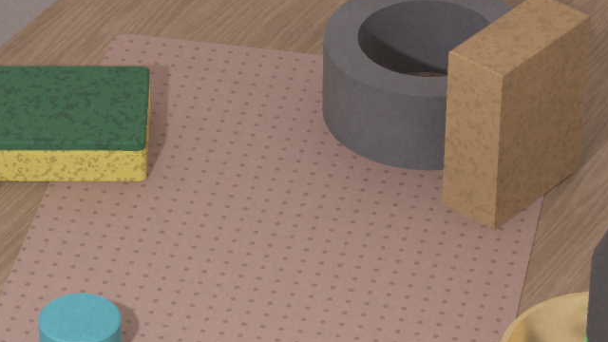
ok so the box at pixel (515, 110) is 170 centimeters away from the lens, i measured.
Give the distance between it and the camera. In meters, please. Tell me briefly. 1.7 meters, going by the figure you gave.
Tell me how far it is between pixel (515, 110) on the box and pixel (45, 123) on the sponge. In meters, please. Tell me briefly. It comes to 0.26 meters.
